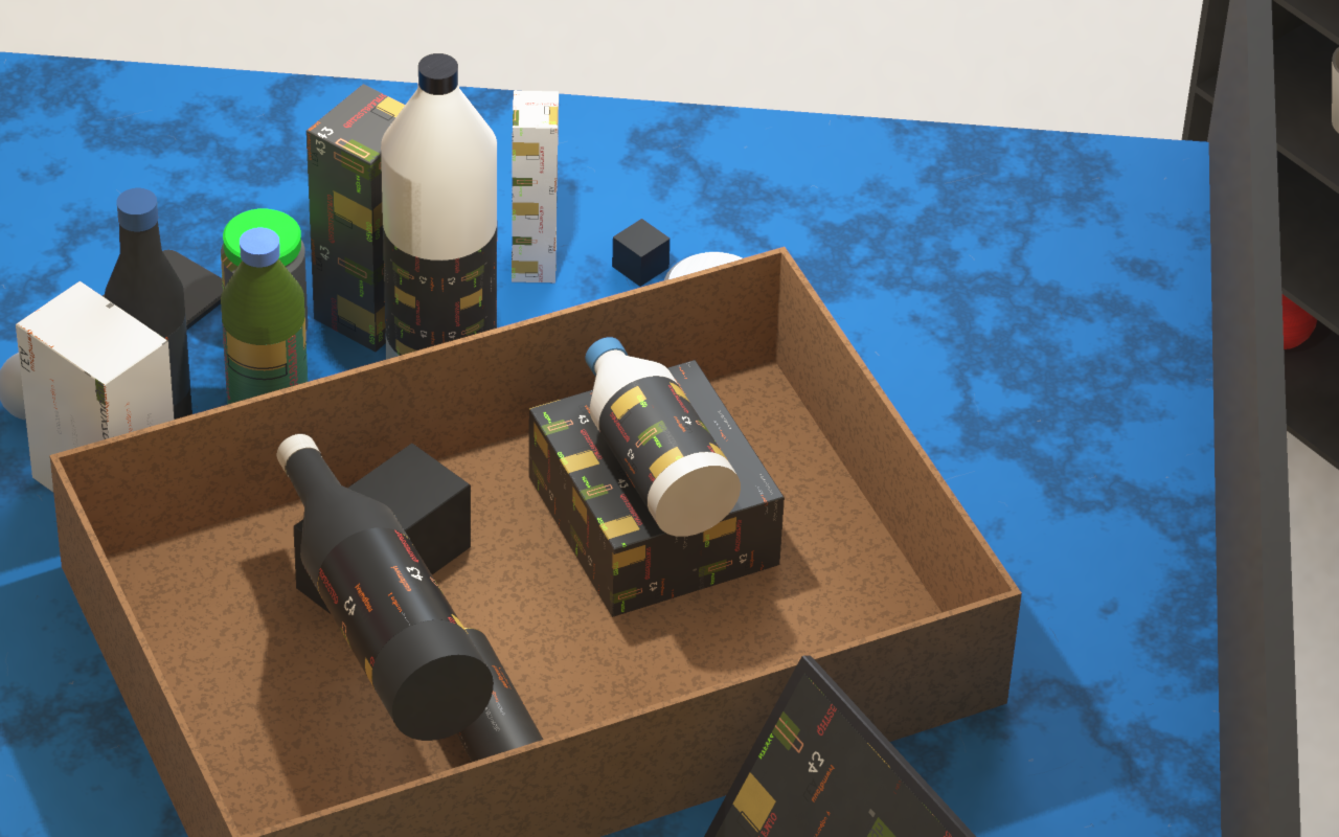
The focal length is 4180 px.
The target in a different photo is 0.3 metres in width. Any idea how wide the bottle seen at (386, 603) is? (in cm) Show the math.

Distance ~ 297.8 cm
Edges: (329, 611), (420, 556)
Span in the image = sqrt((420 - 329)**2 + (611 - 556)**2) = 106 px
Actual span = distance * span in the image / focal length = 297.8 * 106 / 4180 = 7.6 cm
